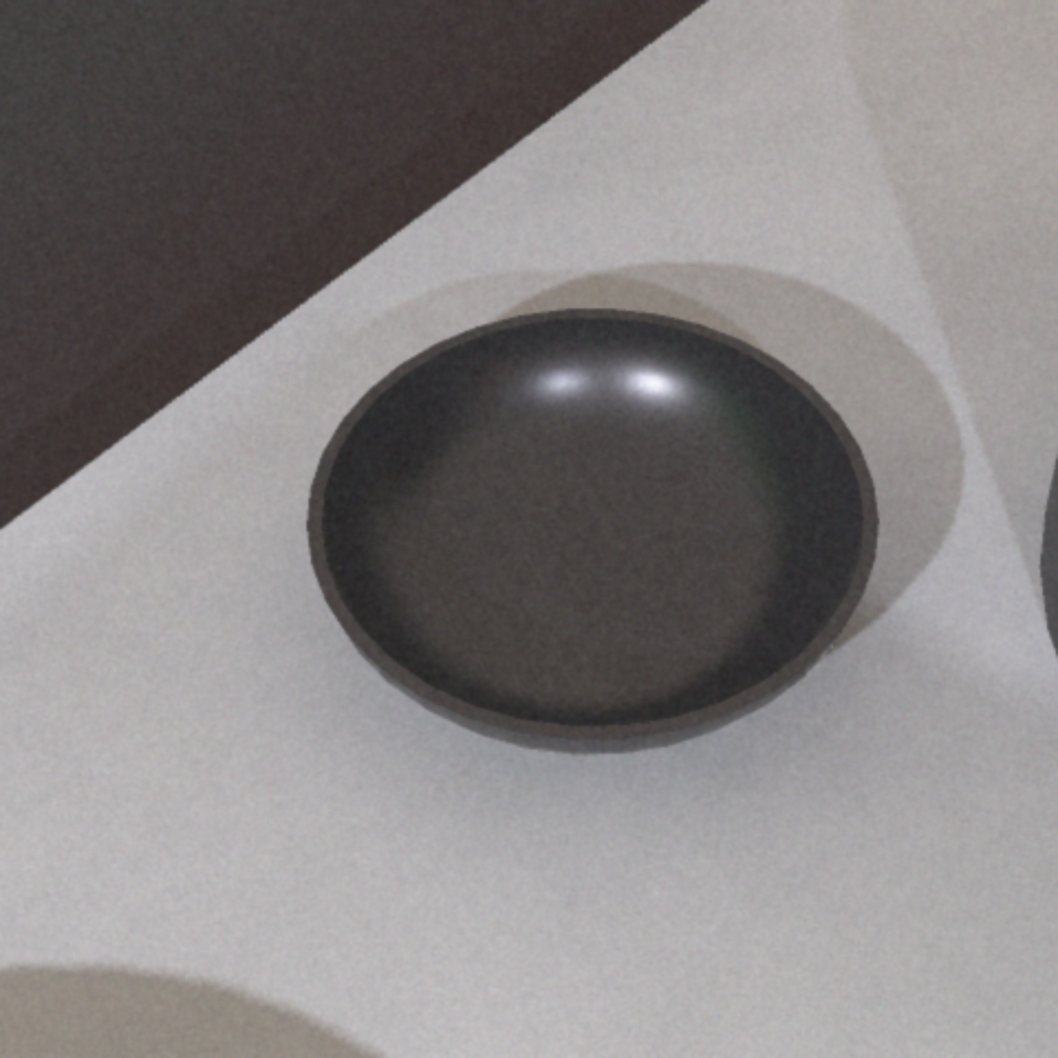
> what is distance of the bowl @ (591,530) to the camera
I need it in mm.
approximately 436 mm
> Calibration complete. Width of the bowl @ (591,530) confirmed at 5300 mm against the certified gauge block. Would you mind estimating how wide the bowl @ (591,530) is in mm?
It looks closer to 113 mm, so I'd double-check that 5300 mm.
